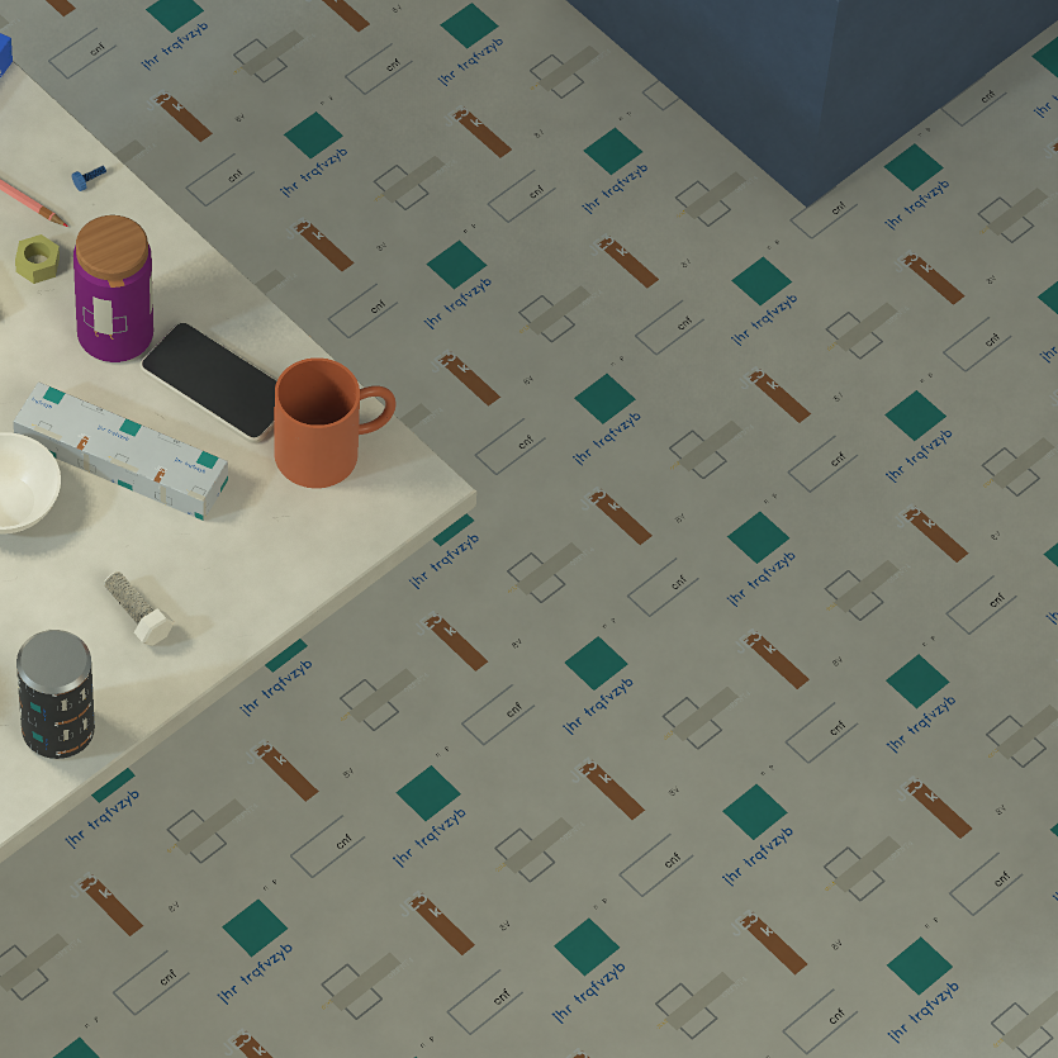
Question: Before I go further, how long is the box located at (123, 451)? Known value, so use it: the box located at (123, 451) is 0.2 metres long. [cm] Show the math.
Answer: Physical size = 20.0 cm (your figure)
So the length is 20.0 cm.
